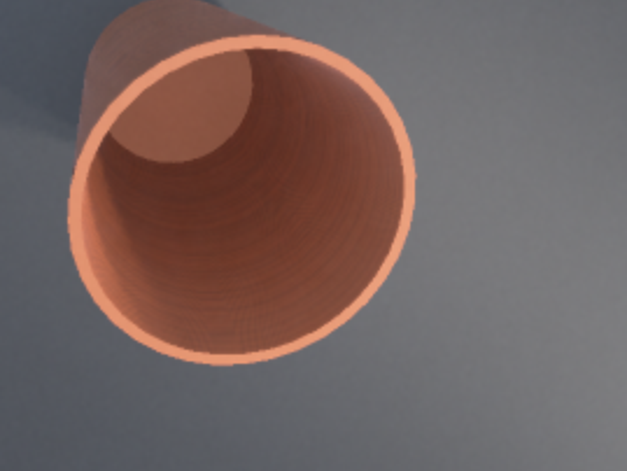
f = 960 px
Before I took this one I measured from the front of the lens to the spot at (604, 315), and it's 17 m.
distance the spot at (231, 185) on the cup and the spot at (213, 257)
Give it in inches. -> Approximately 1.6 inches
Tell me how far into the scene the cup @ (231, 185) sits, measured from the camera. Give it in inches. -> Approximately 12.7 inches
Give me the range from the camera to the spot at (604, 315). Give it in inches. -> It looks closer to 17.1 inches, so I'd double-check that 17 m.
